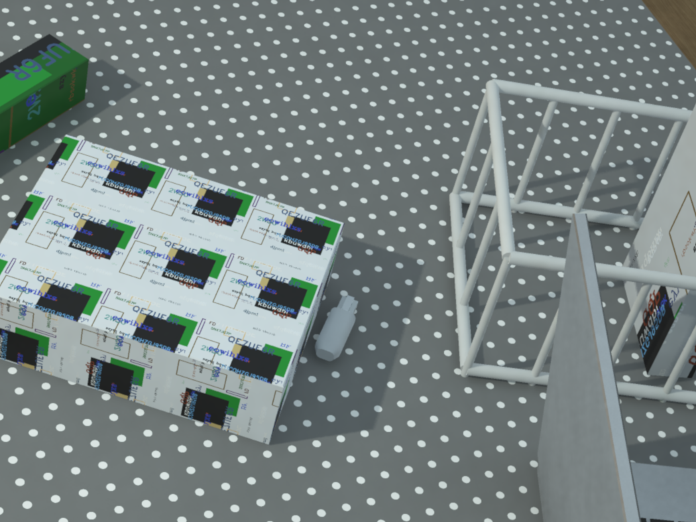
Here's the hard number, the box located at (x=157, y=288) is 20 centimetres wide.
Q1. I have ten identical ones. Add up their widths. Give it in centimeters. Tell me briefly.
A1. That would be 200 centimetres.

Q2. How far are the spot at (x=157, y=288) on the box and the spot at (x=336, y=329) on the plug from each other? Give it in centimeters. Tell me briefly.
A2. It comes to 13.3 centimetres.

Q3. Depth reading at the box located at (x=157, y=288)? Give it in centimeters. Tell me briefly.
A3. The camera is 101 centimetres from the box located at (x=157, y=288).

